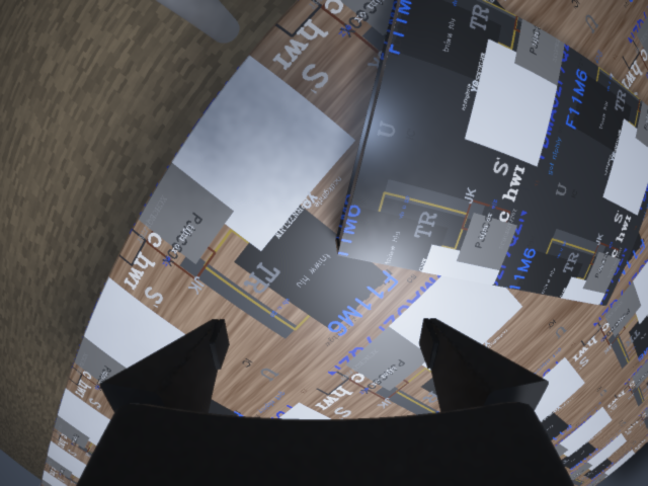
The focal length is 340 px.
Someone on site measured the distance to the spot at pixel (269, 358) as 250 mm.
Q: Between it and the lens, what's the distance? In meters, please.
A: 0.25 m
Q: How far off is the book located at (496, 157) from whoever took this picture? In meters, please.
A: about 0.171 m
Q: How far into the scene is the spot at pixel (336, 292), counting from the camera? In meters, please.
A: about 0.229 m
